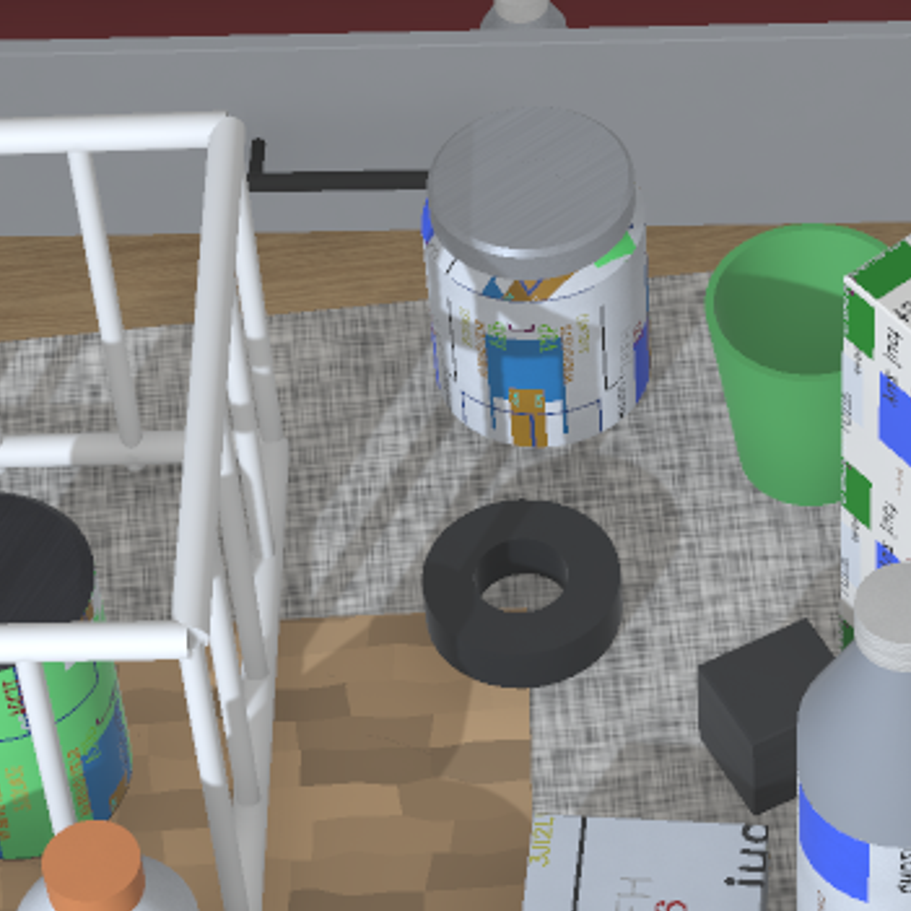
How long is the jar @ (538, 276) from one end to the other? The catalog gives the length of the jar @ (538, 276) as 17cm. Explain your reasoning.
Actual span = 17.0 cm (given)
So the length is 17.0 cm.
